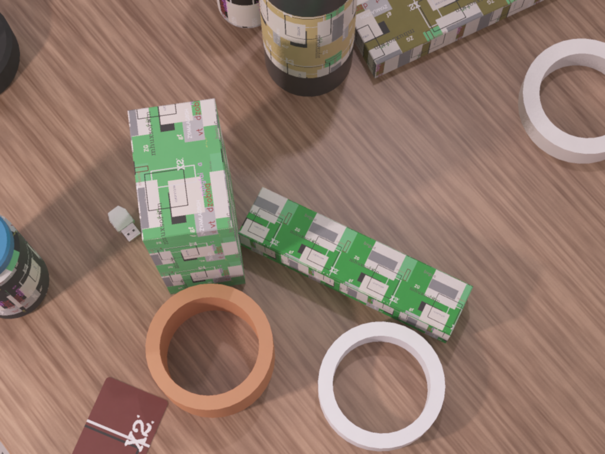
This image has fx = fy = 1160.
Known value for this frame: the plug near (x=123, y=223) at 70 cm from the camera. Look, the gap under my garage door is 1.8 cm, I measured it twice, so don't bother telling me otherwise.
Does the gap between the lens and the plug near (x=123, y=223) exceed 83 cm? No.
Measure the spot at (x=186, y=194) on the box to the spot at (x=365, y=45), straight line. 18.9 cm.
